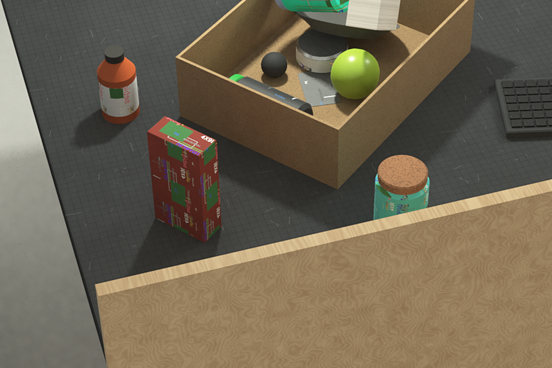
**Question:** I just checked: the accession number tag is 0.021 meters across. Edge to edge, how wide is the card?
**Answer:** ~0.05 meters.

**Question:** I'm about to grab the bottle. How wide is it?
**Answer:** ~0.06 meters.

